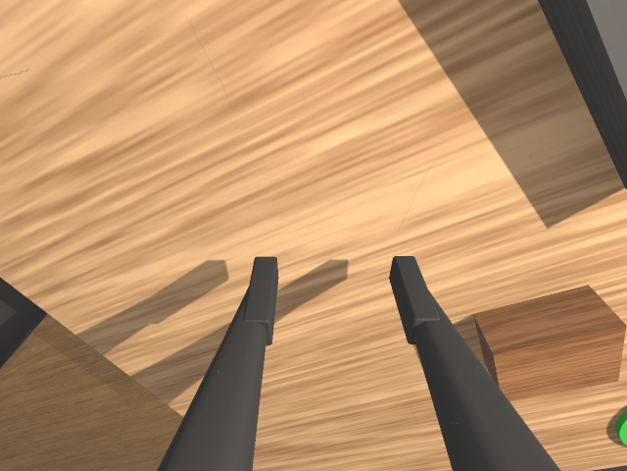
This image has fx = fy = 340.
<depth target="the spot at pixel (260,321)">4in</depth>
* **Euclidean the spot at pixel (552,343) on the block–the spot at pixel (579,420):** 5.3in.
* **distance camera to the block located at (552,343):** 5.8in.
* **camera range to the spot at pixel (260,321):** 4in.
